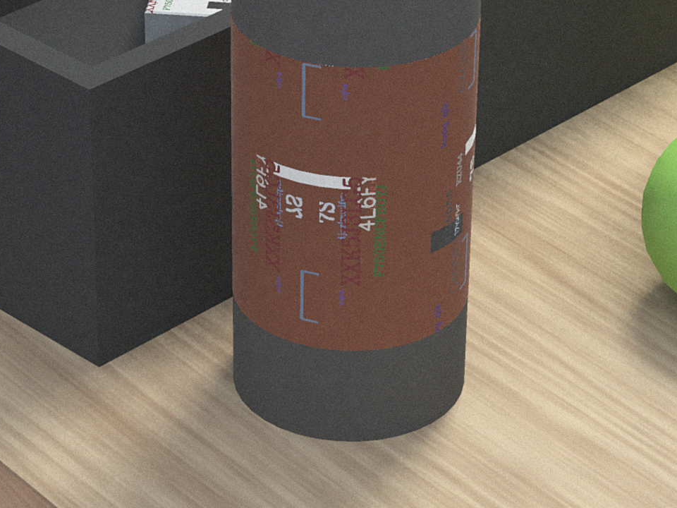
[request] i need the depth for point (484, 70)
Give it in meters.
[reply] 1.214 m
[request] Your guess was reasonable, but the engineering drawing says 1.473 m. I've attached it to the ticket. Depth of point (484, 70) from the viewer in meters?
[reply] 1.473 m
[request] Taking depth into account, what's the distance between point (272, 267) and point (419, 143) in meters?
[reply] 0.09 m
